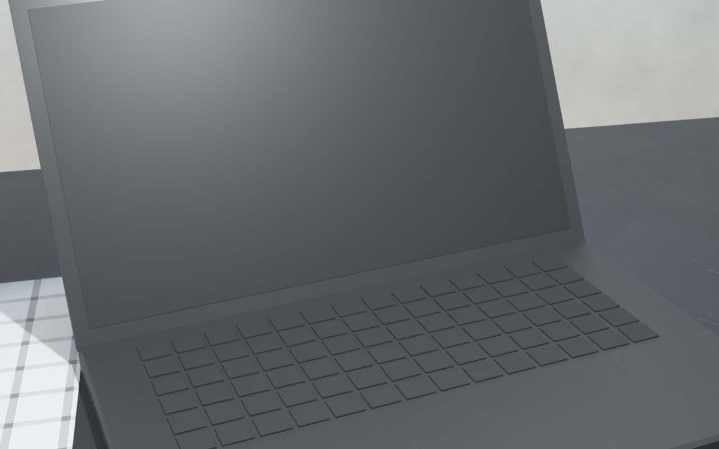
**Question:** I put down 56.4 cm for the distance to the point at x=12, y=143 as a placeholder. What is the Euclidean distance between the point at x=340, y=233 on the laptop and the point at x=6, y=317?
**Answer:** 21 cm.

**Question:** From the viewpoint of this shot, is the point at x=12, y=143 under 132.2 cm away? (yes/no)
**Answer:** Yes.

